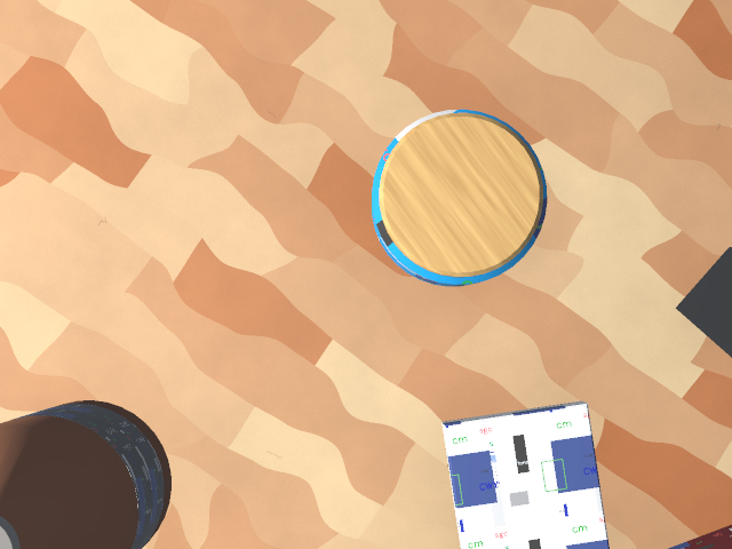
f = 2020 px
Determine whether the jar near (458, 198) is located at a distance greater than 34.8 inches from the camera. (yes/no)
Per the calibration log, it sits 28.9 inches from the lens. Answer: no
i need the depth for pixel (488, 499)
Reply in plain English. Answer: 31.2 inches.
